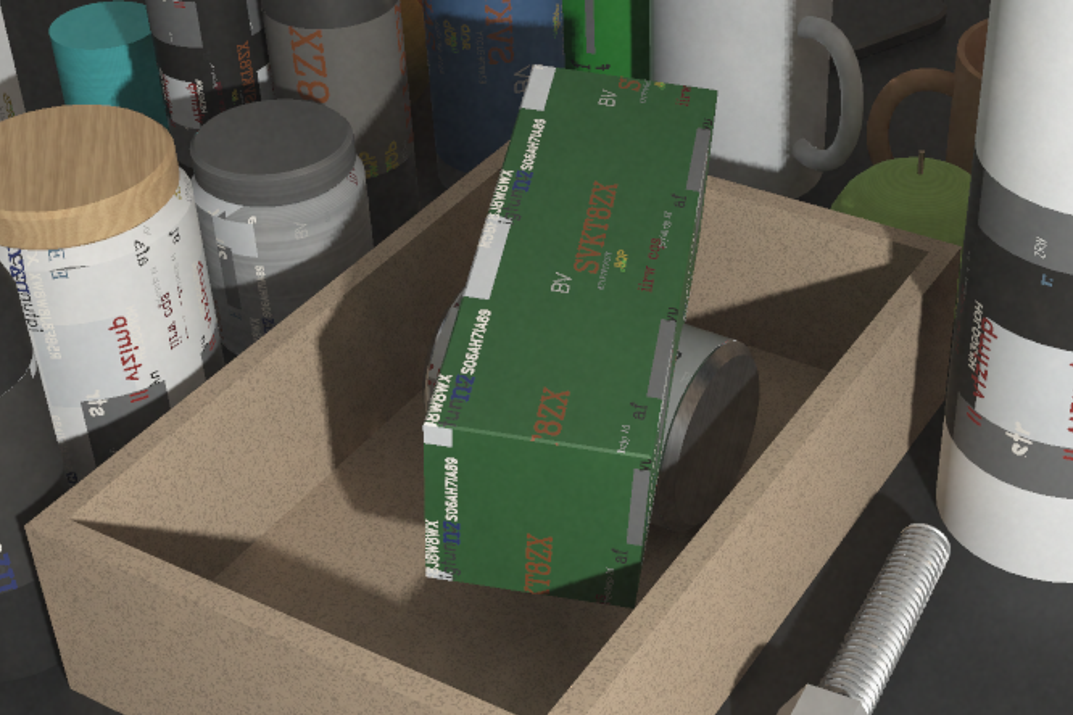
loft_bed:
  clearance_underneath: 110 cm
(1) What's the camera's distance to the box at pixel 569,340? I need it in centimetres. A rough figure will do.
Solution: 59
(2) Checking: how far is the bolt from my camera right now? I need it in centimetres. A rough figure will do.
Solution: 61
